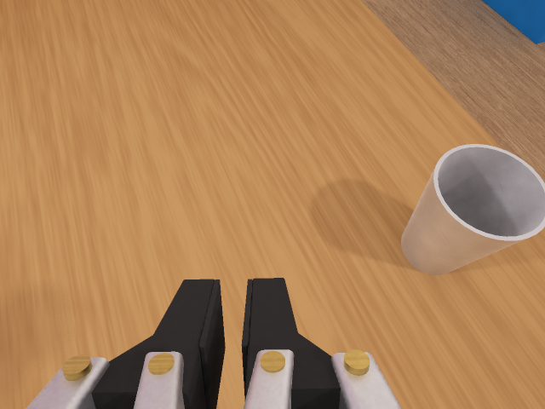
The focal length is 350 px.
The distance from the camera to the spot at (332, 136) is 41 centimetres.
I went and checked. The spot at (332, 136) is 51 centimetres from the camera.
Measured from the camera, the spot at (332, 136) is 51 centimetres away.
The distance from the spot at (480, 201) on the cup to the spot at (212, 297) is 36 centimetres.
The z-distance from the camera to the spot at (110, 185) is 47 centimetres.
